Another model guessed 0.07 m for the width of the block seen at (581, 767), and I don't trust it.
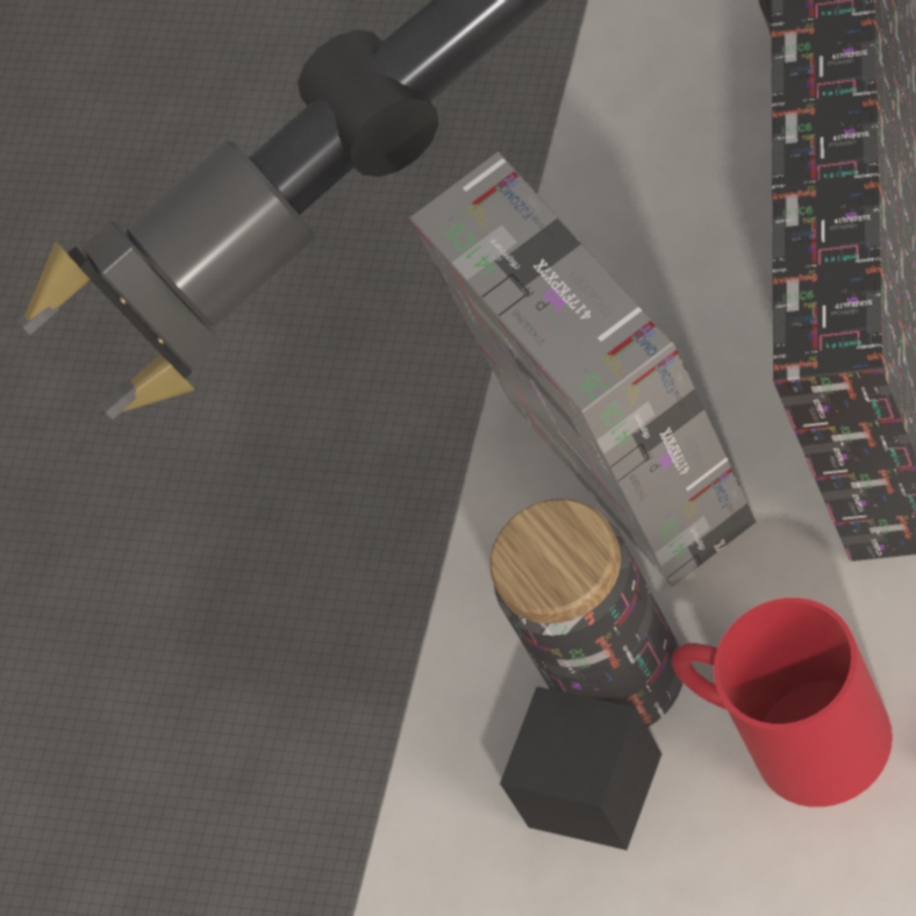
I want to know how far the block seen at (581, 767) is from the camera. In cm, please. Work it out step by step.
Physical size ≈ 7.8 cm
Edges: (515, 743), (648, 792)
Apparent size = √((648 − 515)² + (792 − 743)²) = 142 px
Focal length ≈ 4080 px
Depth = focal length × physical size ÷ apparent size = 4080 × 7.8 ÷ 142 = 224.1 cm
